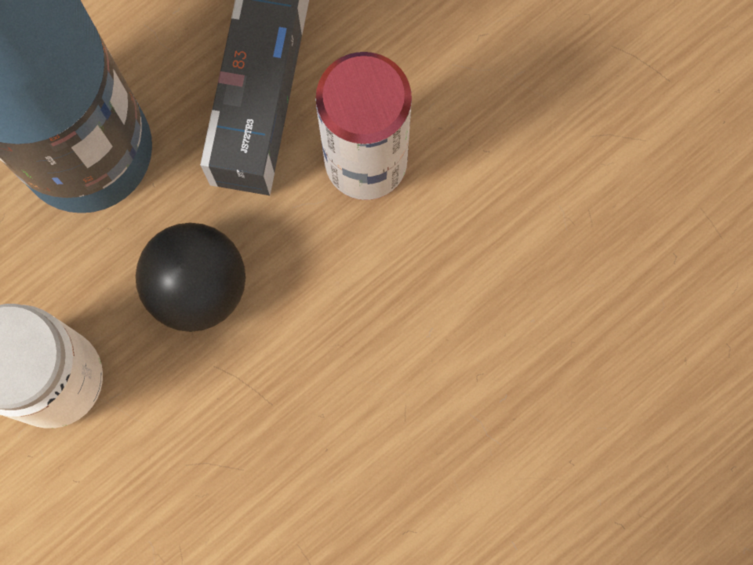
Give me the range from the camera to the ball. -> 79 cm
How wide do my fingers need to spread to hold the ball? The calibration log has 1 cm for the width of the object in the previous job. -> 6 cm
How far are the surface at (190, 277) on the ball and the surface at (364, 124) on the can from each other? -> 14 cm
